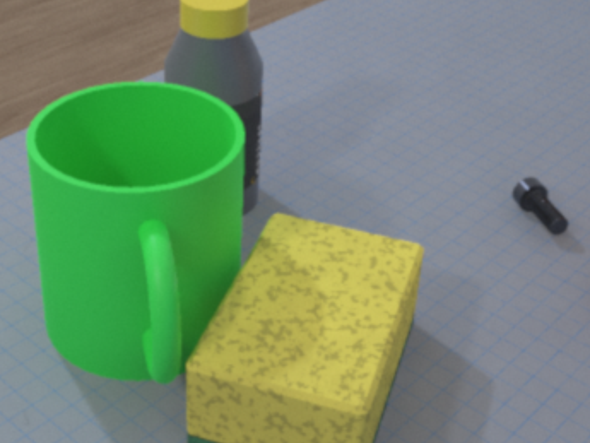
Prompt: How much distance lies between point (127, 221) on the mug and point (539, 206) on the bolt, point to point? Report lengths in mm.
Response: They're about 222 millimeters apart.

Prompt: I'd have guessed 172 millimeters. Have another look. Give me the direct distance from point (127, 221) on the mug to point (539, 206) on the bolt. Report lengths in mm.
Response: Straight line: 222 millimeters.

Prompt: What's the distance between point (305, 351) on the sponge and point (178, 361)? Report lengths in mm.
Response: About 44 millimeters apart.

